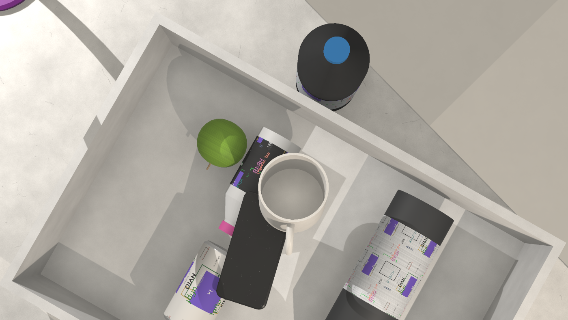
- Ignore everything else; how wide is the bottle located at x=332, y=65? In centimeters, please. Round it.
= 9
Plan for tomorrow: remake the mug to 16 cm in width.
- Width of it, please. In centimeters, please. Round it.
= 9
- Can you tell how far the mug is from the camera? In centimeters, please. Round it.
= 150
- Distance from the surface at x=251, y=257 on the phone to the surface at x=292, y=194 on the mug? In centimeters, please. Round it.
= 10
